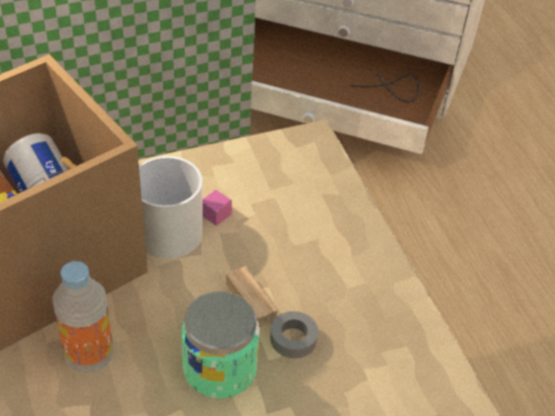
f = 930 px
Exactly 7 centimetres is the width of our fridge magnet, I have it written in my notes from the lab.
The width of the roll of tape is 6 centimetres.
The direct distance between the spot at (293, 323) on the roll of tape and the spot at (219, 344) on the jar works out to 16 centimetres.
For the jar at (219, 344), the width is 8 centimetres.
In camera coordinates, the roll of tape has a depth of 114 centimetres.
